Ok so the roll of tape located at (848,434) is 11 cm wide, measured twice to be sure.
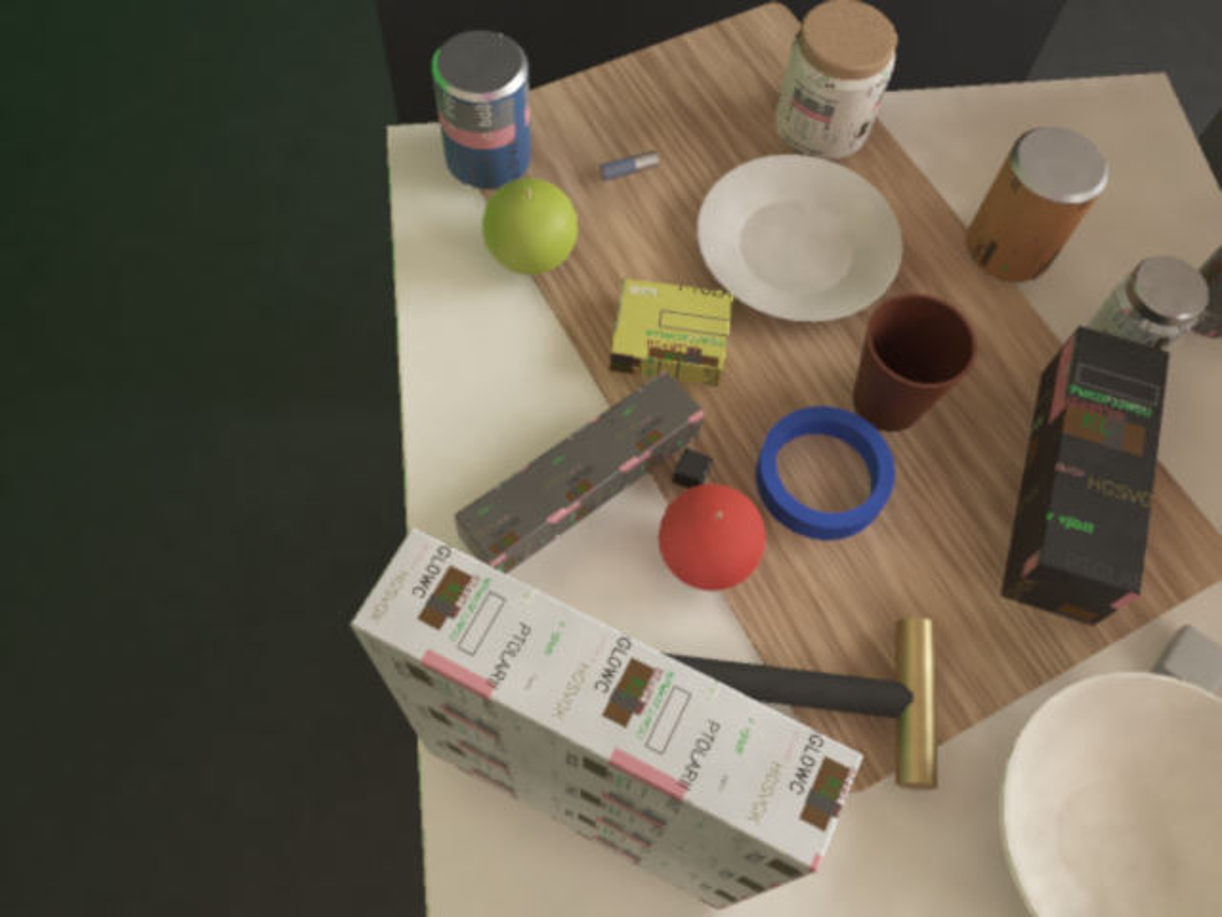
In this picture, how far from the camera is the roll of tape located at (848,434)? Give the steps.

True size: about 11.0 cm, as given
Edge pixels: (765, 443), (884, 503)
Apparent size = sqrt((884 - 765)^2 + (503 - 443)^2) = 133 px
Focal length: about 1070 px
Depth = focal length * true size / apparent size = 1070 * 11.0 / 133 = 88.5 cm
